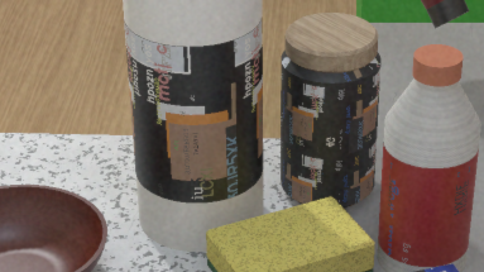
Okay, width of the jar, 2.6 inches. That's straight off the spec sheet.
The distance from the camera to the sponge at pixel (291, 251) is 34.6 inches.
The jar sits 35.9 inches from the camera.
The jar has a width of 2.6 inches.
